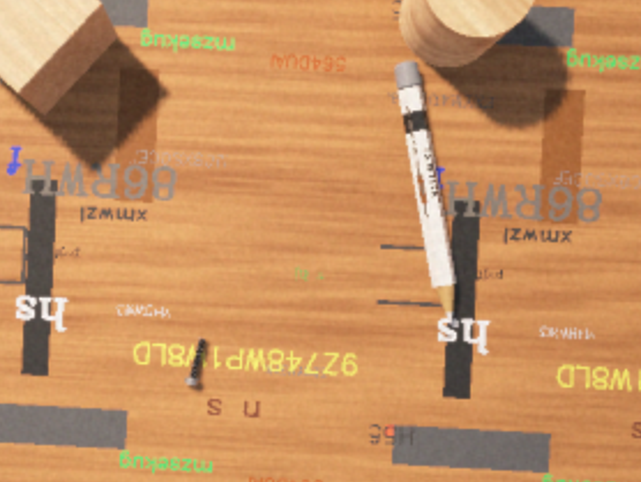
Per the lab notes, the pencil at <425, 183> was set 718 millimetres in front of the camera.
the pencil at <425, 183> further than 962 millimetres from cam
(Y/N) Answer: N.
